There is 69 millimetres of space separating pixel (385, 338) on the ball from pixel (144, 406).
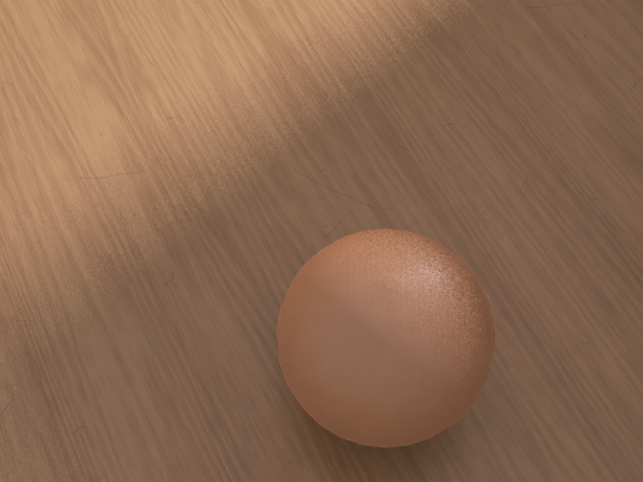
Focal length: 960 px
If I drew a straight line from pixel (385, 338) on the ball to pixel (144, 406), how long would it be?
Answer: 69 millimetres
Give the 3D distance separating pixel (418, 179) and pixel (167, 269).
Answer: 71 millimetres
